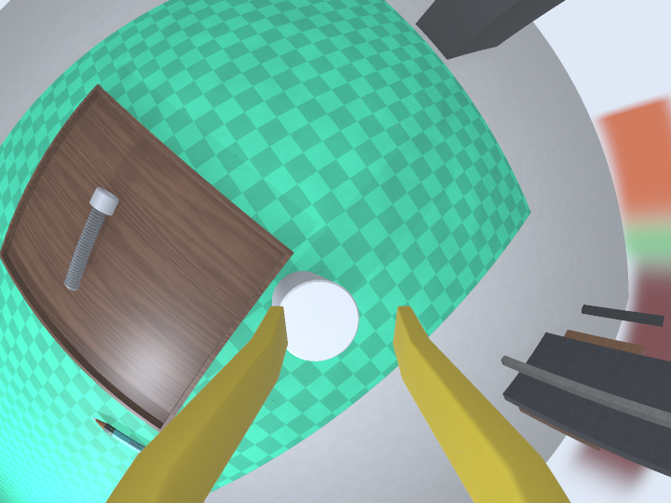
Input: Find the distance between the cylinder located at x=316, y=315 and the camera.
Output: Somewhere near 15.2 cm.
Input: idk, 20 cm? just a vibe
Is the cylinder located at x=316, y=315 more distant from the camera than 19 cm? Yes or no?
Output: No.
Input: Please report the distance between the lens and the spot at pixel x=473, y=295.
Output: Close to 129.7 cm.
